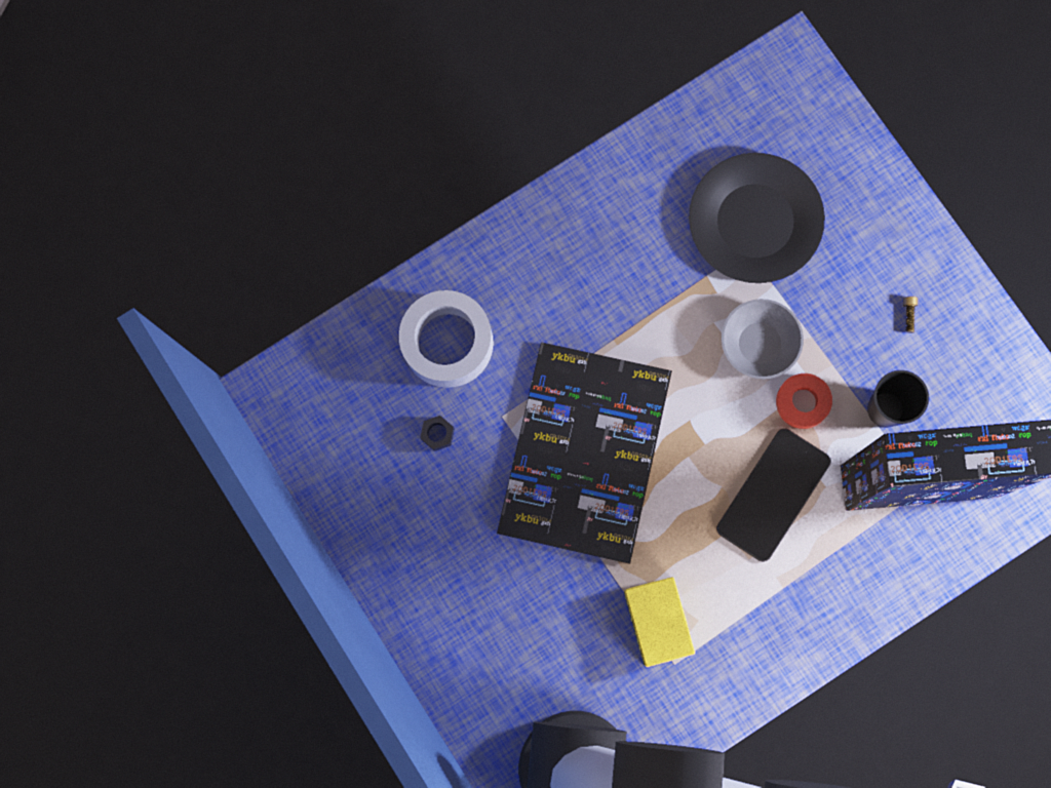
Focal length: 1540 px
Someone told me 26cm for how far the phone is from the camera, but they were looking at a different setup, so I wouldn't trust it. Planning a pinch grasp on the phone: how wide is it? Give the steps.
Distance from the camera ≈ 192.4 cm
Edges: (747, 478), (800, 511)
Span in pixels = √((800 - 747)² + (511 - 478)²) = 62 px
Actual span = distance from the camera × span in pixels / focal length = 192.4 × 62 / 1540 = 7.7 cm
